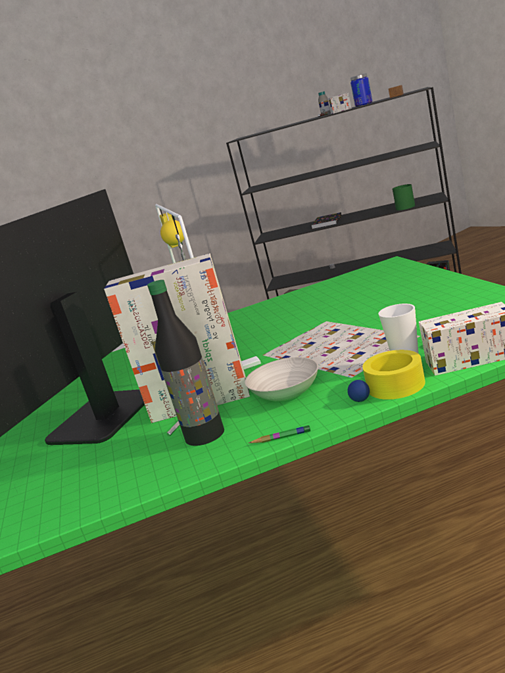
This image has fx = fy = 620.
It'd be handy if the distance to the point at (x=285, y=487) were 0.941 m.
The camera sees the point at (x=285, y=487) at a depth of 2.217 m.
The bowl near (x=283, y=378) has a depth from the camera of 1.271 m.
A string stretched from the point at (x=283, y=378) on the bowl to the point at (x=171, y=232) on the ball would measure 0.475 m.
